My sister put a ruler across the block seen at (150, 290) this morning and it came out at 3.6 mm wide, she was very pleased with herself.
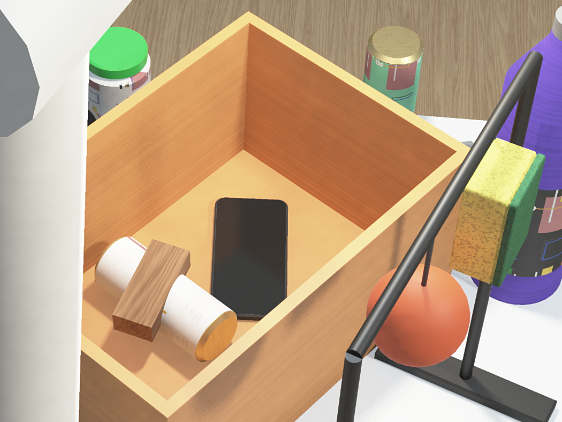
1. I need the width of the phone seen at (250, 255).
approximately 7 cm
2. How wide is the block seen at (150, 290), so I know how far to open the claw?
Roughly 3.6 cm. The 3.6 mm figure must have the wrong number or unit.
